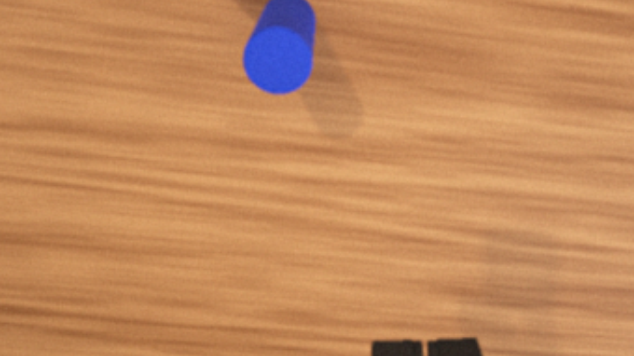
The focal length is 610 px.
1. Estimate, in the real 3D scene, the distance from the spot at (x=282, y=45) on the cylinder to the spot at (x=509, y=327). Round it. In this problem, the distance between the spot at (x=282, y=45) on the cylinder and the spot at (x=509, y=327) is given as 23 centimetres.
I'll go with the given 23 centimetres.
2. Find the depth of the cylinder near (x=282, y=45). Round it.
Depth: 21 centimetres.
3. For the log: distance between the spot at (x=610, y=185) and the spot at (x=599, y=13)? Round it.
Straight line: 9 centimetres.
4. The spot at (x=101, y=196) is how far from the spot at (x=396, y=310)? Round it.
17 centimetres
